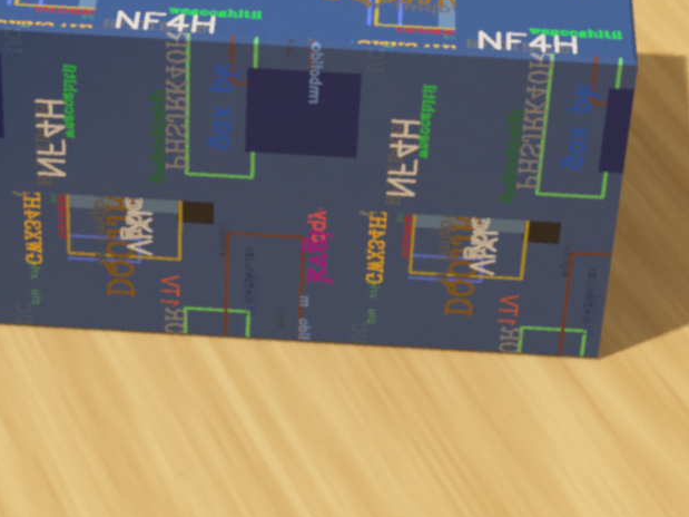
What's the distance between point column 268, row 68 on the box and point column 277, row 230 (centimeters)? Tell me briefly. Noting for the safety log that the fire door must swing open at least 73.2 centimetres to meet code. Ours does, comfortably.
About 3.4 cm apart.
